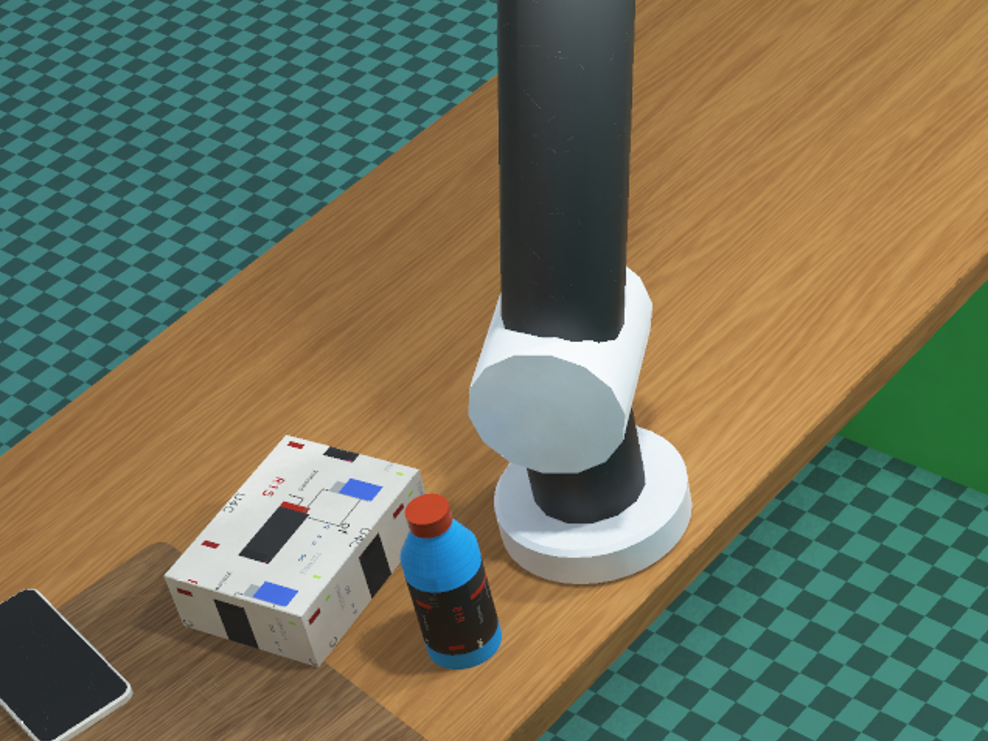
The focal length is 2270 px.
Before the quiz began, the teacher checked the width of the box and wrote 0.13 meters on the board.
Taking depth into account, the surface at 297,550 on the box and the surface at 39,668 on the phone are 0.16 meters apart.
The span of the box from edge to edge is 0.13 meters.
